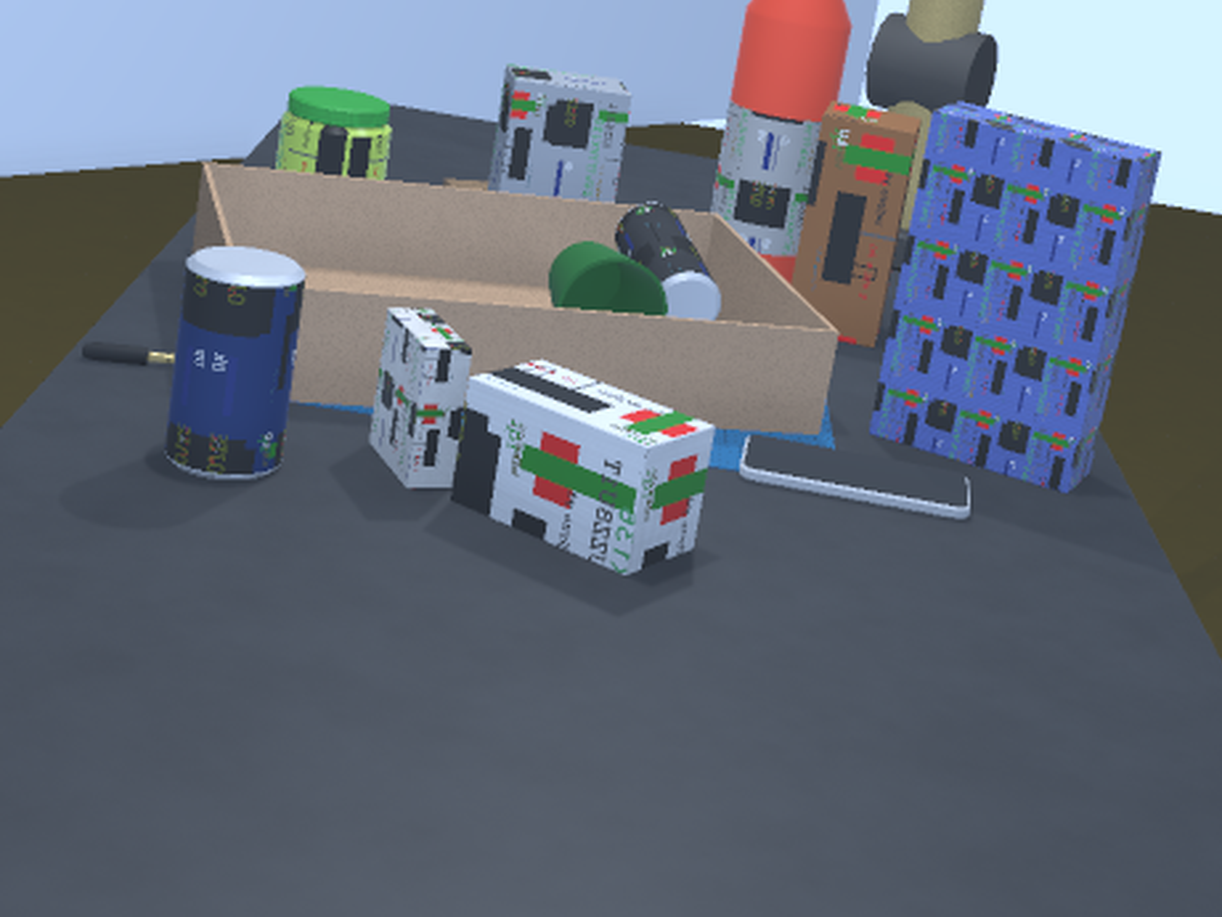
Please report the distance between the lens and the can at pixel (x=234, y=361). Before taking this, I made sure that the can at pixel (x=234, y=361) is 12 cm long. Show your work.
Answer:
Real span ≈ 12.0 cm, as given
Endpoints: (219, 479), (248, 248)
Span in the image = sqrt((248 - 219)^2 + (479 - 248)^2) = 233 px
Focal length ≈ 2250 px
Distance from the camera = focal length * real span / span in the image = 2250 * 12.0 / 233 = 115.9 cm
